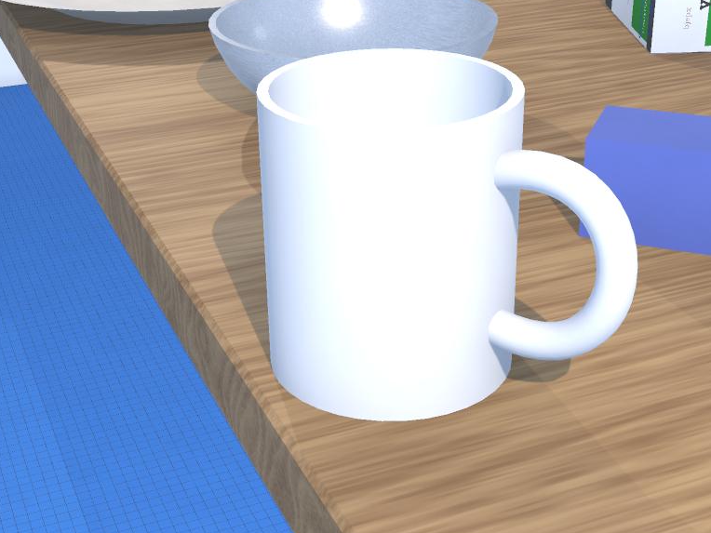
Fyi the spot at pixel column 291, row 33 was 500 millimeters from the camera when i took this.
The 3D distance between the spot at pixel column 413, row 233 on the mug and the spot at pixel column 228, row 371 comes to 78 millimeters.
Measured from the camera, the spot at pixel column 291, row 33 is 500 millimeters away.
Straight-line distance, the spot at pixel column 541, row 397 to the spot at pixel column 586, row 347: 26 millimeters.
